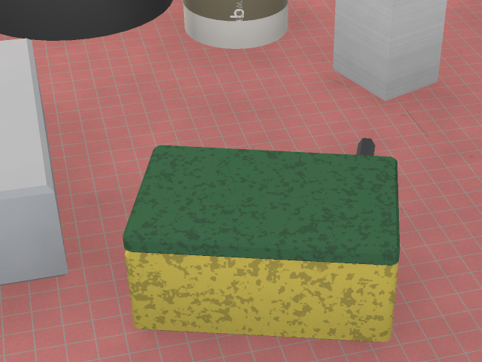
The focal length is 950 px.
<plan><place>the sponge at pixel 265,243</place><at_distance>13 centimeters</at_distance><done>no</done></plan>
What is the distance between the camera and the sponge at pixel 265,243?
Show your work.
Actual size ≈ 8.4 cm
Endpoints: (122, 235), (398, 249)
Size in the image = √((398 − 122)² + (249 − 235)²) = 276 px
Distance from the camera = focal length × actual size ÷ size in the image = 950 × 8.4 ÷ 276 = 28.9 cm
